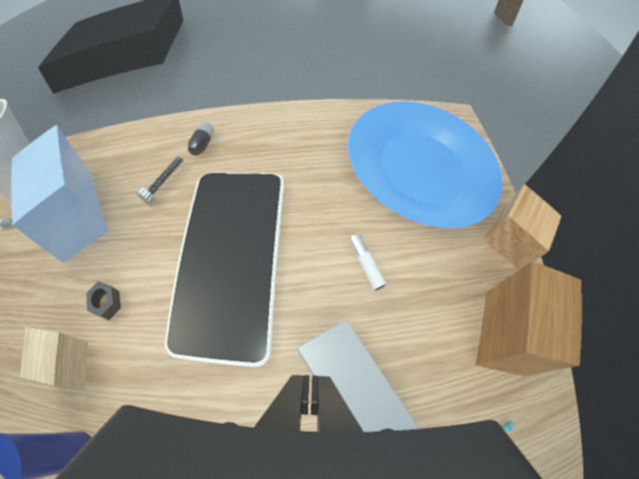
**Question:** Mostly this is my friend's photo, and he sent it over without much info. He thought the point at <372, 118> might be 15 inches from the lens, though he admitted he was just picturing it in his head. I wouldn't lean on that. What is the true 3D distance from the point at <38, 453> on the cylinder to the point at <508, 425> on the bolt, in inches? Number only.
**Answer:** 12.4

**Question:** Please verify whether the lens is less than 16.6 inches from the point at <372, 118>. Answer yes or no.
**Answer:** yes

